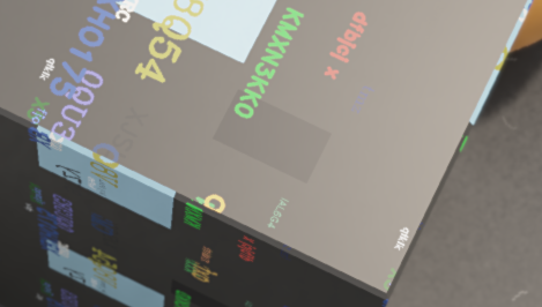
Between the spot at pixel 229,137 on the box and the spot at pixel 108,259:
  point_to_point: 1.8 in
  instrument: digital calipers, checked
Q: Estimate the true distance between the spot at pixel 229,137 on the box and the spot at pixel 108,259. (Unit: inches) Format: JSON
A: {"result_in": 1.8}
